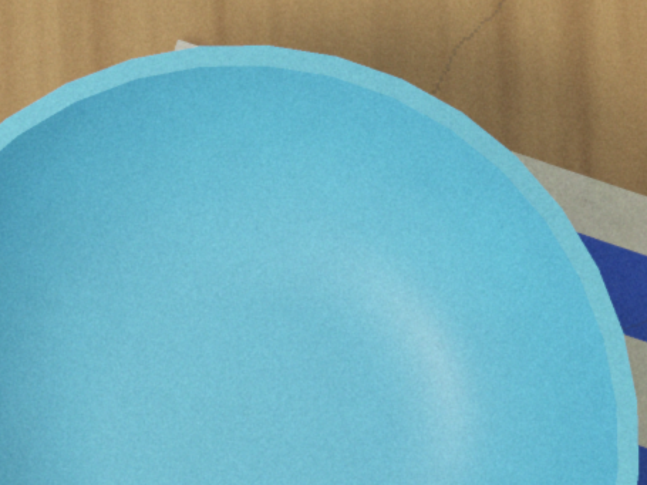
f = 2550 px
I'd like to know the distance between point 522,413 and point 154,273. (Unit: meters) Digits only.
0.062
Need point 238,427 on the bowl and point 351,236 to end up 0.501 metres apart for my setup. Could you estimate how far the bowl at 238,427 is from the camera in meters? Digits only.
0.401
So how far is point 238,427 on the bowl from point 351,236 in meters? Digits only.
0.035
